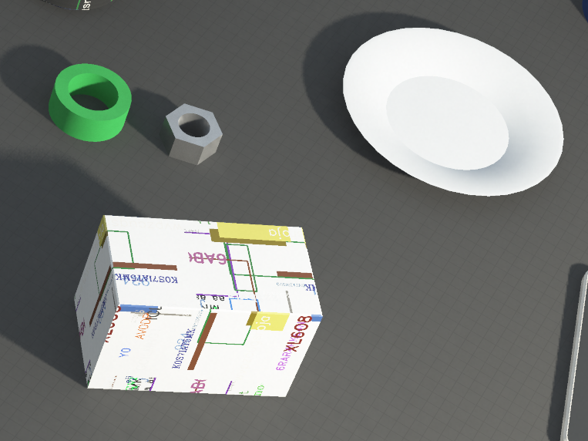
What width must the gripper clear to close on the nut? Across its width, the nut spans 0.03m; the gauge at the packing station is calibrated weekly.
0.03m
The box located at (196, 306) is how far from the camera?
about 1.14m
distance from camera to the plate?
about 1.36m
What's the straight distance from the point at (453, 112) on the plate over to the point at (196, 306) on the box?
about 0.28m
